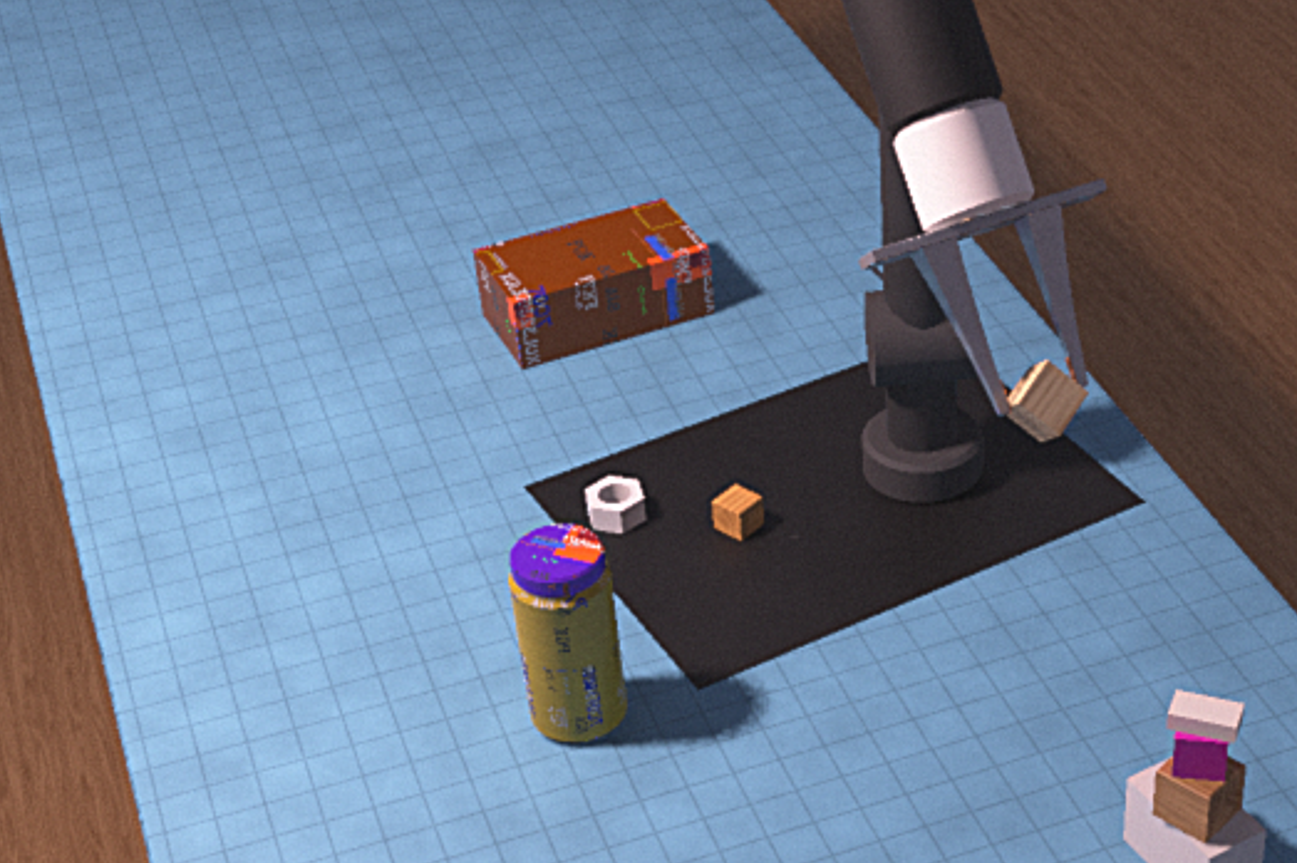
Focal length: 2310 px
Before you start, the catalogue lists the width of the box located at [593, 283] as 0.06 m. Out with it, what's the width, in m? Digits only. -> 0.06
